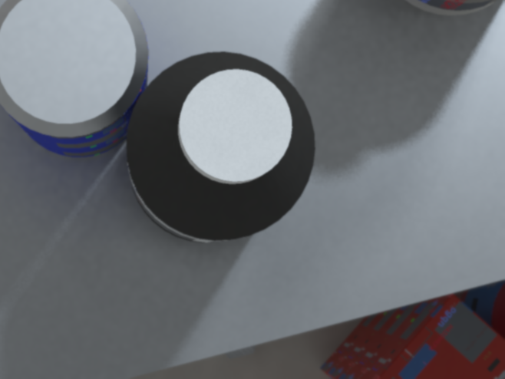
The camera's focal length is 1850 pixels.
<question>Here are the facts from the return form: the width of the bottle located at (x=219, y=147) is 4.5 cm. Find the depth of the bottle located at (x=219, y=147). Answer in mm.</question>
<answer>Relative to the camera, the bottle located at (x=219, y=147) sits at a depth of 375 mm.</answer>
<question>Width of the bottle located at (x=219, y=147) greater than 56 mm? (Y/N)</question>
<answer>N</answer>
